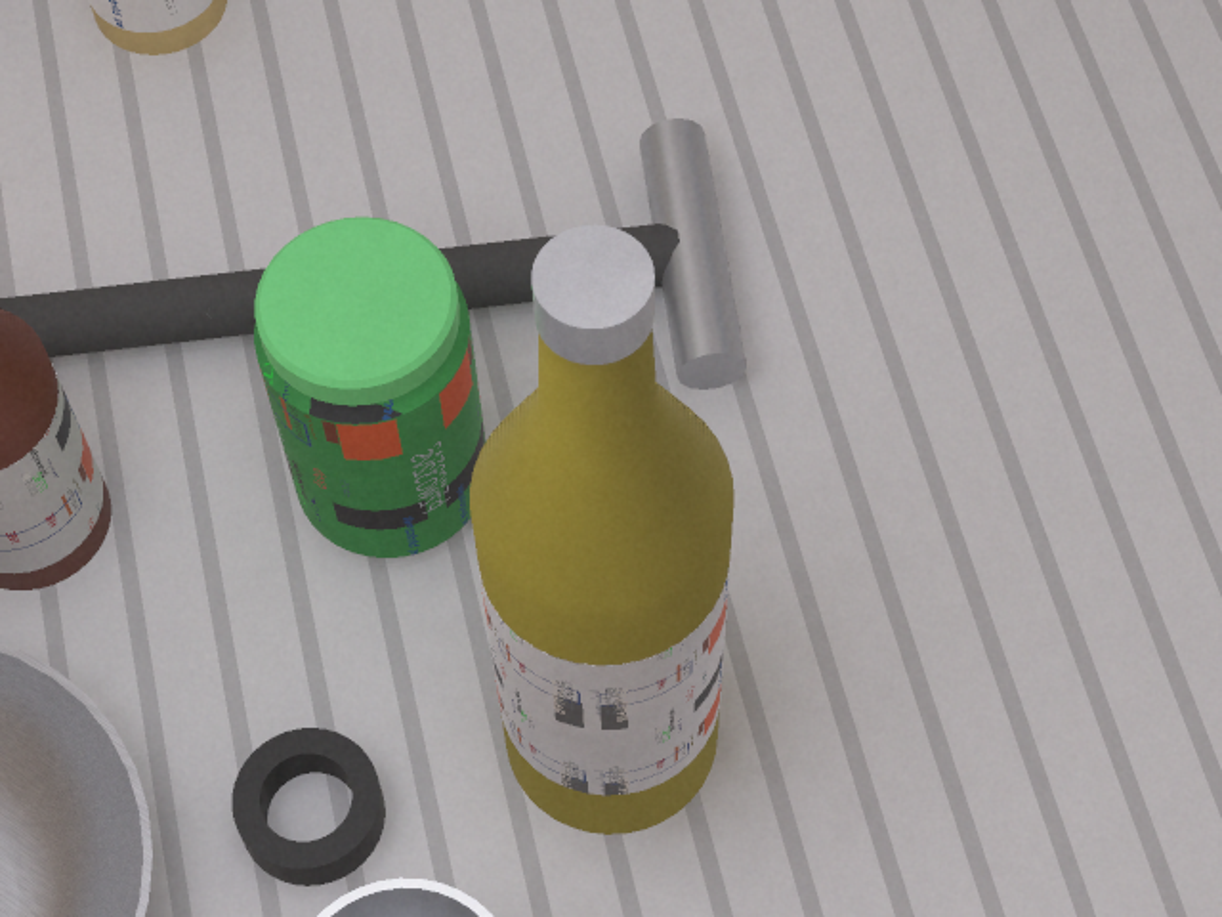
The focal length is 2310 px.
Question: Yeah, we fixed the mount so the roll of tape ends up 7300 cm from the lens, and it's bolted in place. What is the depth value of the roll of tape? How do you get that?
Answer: 7300 cm can't be right, so I'll go by the picture.
Real size ≈ 5.1 cm
Endpoints: (238, 830), (379, 783)
Size in the image = sqrt((379 - 238)^2 + (830 - 783)^2) = 149 px
Distance = focal length * real size / size in the image = 2310 * 5.1 / 149 = 79.1 cm
